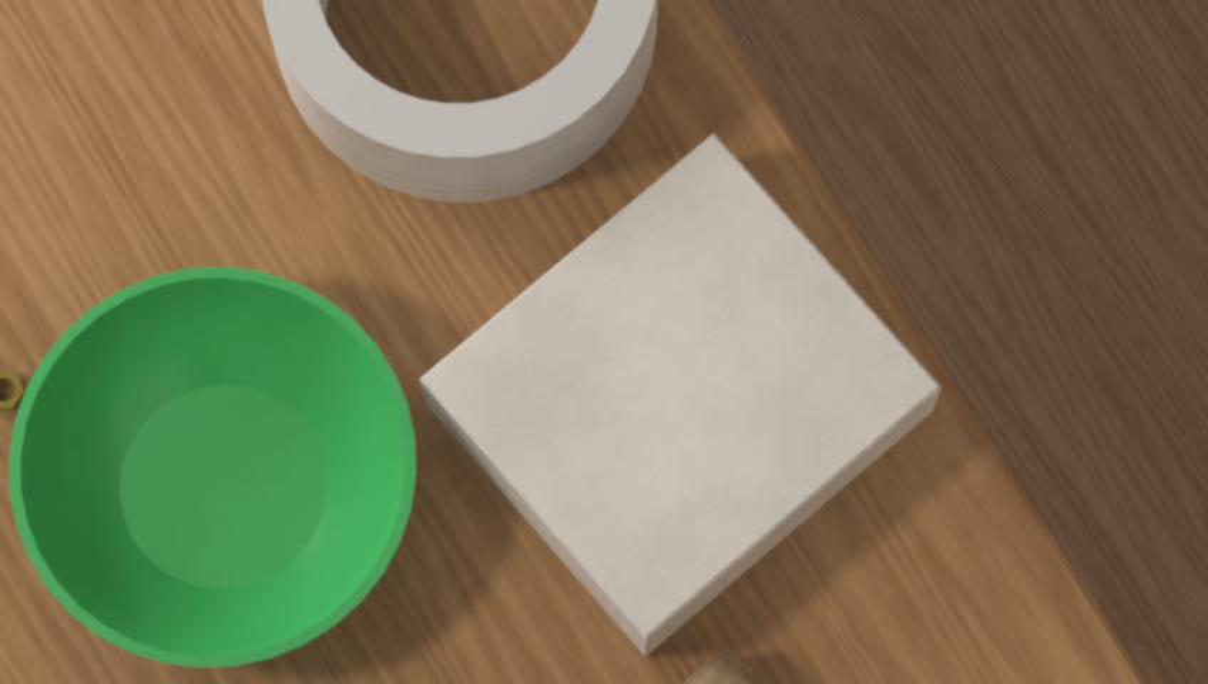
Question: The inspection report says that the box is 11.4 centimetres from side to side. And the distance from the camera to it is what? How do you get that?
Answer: Real size = 11.4 cm (given)
Endpoints: (528, 521), (830, 263)
Apparent size = sqrt((830 - 528)**2 + (521 - 263)**2) = 397 px
Focal length ~ 4290 px
Distance from the camera = focal length * real size / apparent size = 4290 * 11.4 / 397 = 123.2 cm
